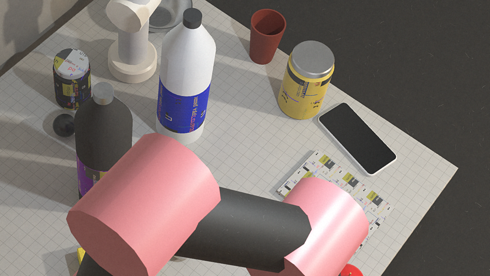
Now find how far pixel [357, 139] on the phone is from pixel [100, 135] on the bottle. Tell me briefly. 0.55 metres or so.
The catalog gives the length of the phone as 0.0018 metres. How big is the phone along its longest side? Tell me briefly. 0.0018 metres can't be right. It looks like about 0.15 metres.
